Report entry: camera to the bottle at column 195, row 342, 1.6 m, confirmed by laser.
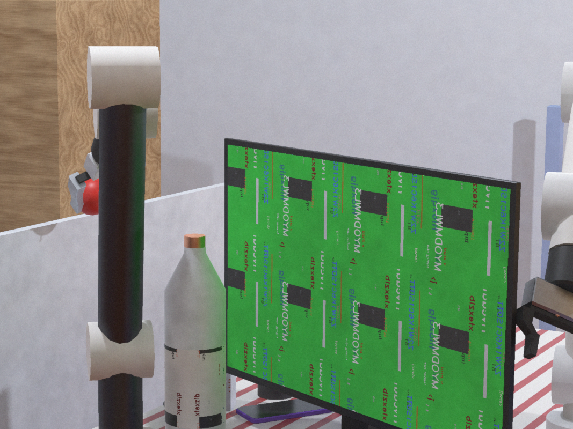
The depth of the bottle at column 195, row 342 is 1.6 m.
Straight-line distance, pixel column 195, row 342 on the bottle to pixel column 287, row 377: 0.12 m.
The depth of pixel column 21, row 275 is 1.86 m.
